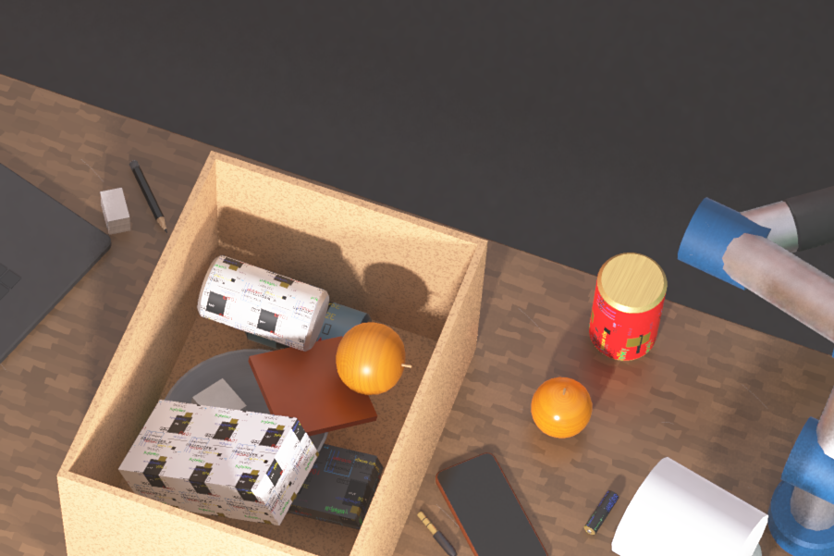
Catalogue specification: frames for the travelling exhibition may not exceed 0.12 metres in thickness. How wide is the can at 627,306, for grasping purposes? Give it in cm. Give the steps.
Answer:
Distance from the camera ~ 328.1 cm
Edges: (594, 301), (661, 312)
Apparent span = sqrt((661 - 594)**2 + (312 - 301)**2) = 68 px
Focal length ~ 3120 px
True span = distance from the camera * apparent span / focal length = 328.1 * 68 / 3120 = 7.2 cm
